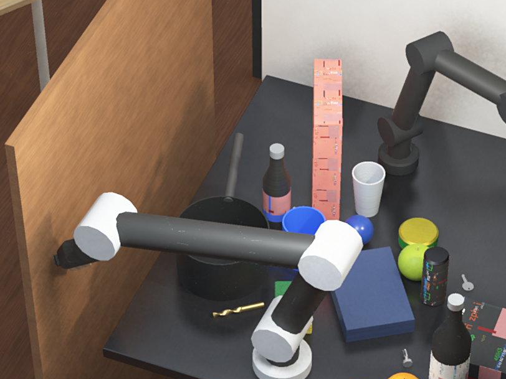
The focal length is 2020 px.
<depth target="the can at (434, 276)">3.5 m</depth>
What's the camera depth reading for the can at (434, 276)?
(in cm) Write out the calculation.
Distance from the camera: about 350.0 cm (your figure)
There's nothing to calculate: the depth is 350.0 cm.
